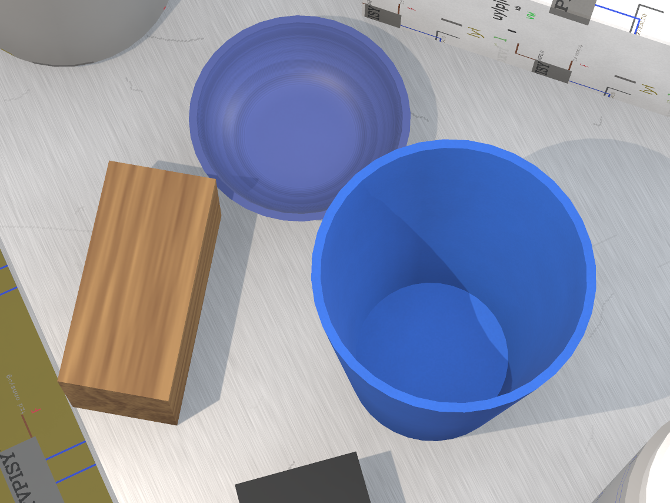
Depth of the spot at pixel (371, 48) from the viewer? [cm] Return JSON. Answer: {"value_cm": 66.1}
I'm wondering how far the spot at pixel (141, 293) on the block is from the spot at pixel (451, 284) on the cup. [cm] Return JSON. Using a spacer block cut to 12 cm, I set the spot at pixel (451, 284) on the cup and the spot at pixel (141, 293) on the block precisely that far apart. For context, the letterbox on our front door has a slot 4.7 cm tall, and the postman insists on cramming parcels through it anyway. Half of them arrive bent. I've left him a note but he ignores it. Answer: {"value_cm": 12}
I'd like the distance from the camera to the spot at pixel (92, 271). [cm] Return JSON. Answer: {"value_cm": 61.4}
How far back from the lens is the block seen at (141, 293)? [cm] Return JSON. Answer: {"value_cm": 61.2}
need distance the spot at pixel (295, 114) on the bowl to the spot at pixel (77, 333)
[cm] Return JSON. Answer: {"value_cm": 13}
